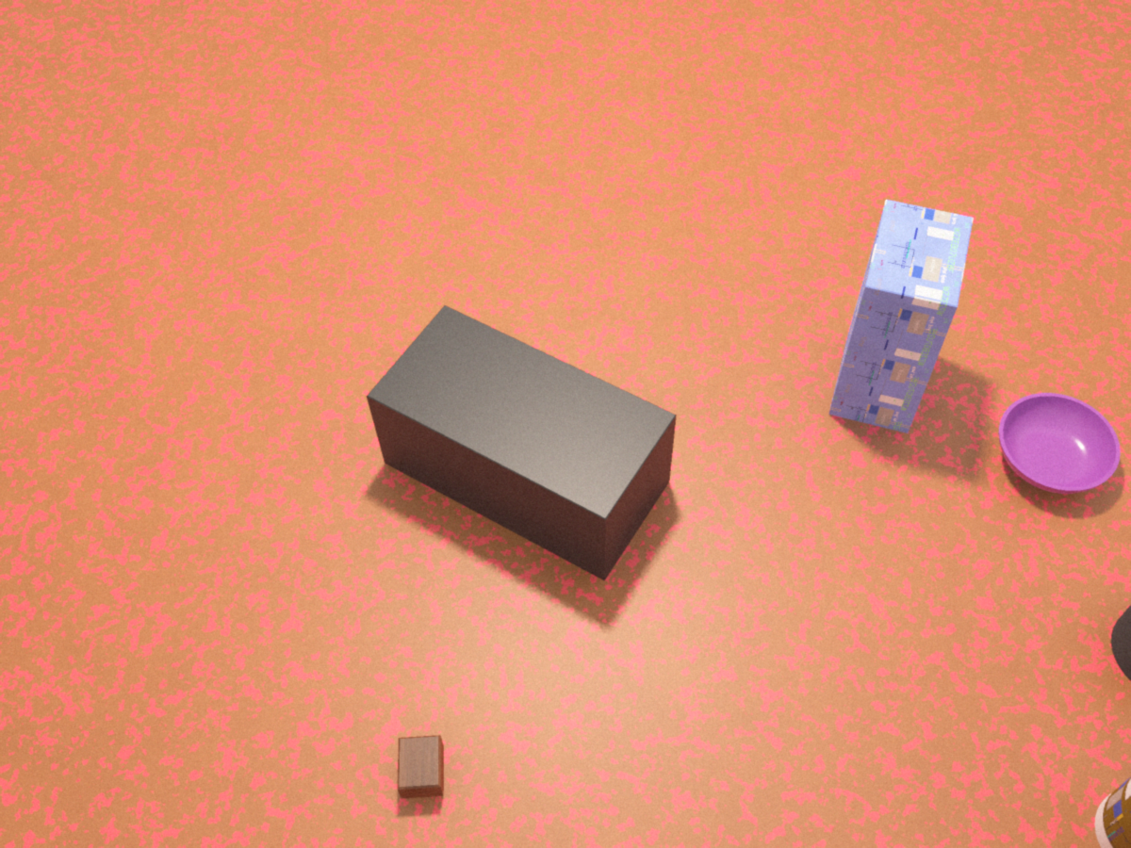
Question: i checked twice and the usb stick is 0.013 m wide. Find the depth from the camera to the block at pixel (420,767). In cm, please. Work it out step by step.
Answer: Actual size ~ 3.1 cm
Edge pixels: (398, 766), (443, 766)
Apparent size = 443 - 398 = 45 px
Focal length ~ 1180 px
Depth = focal length * actual size / apparent size = 1180 * 3.1 / 45 = 81.3 cm
